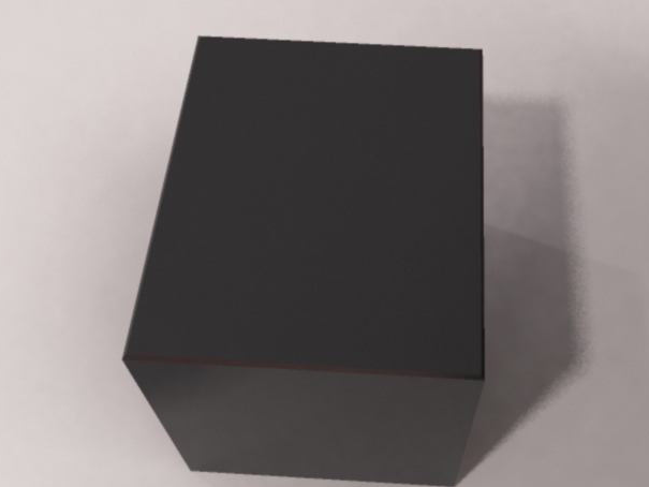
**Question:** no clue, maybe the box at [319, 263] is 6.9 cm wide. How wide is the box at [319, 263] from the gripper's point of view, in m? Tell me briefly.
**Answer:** Close to 0.072 meters.

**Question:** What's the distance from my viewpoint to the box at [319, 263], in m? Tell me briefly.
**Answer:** Maybe 0.181 meters.

